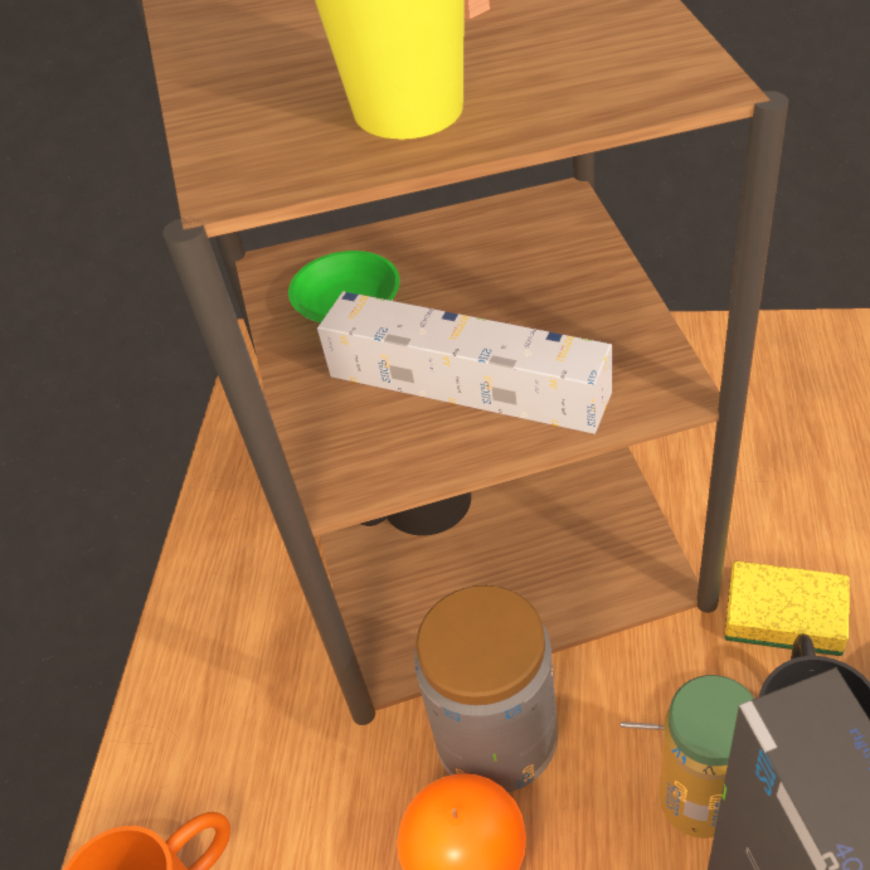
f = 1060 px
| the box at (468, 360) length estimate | 0.191 metres |
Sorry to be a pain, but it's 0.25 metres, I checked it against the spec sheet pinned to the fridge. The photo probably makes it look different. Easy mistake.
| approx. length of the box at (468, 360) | 0.25 metres |
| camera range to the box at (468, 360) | 0.861 metres |
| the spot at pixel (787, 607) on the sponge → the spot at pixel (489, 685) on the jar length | 0.36 metres |
